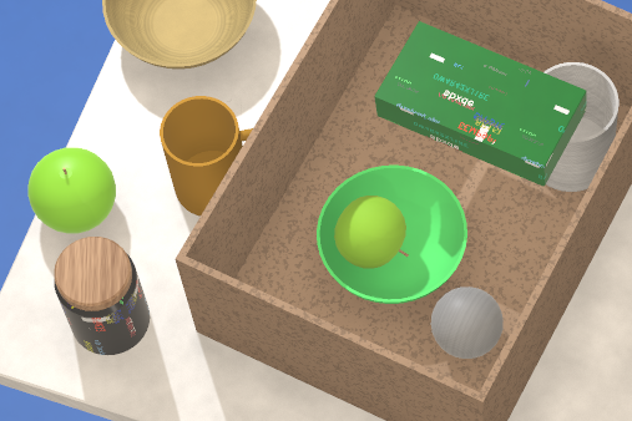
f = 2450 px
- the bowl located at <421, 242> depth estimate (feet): 7.6
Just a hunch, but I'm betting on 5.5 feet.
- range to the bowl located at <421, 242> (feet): 7.6
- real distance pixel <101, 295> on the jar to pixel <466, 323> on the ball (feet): 1.1
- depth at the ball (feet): 7.3
